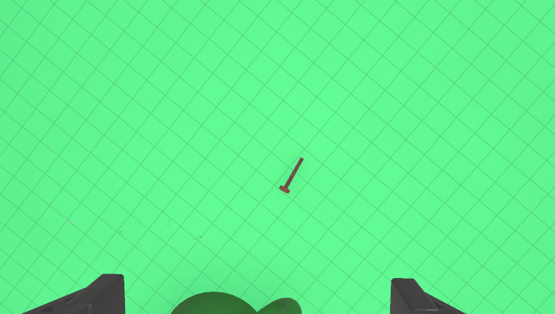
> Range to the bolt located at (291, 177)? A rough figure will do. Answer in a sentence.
It's roughly 0.24 meters from the lens.
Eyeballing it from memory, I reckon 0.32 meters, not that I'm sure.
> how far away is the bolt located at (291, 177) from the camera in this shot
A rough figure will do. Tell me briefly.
About 0.24 meters.
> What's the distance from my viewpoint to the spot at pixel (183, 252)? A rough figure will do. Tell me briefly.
Around 0.25 meters.
